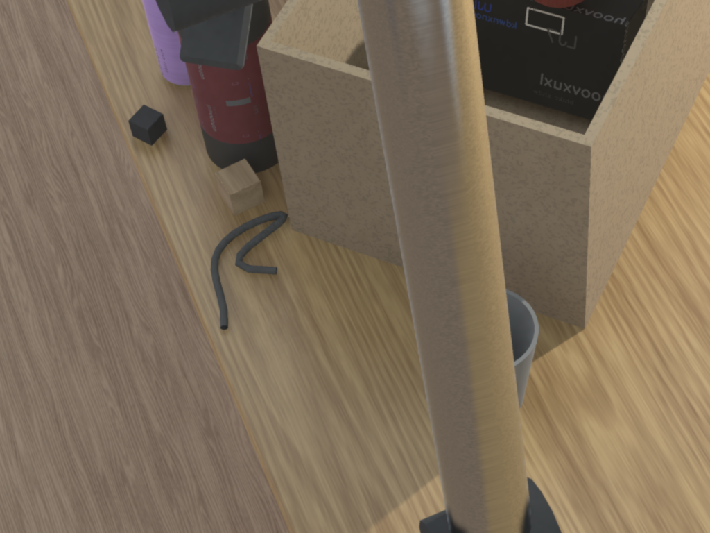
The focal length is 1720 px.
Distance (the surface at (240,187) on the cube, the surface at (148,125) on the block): 11.7 centimetres
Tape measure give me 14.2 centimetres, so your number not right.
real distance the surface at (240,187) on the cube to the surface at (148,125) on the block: 14.2 centimetres
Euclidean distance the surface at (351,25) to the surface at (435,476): 45.3 centimetres
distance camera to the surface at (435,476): 156.1 centimetres
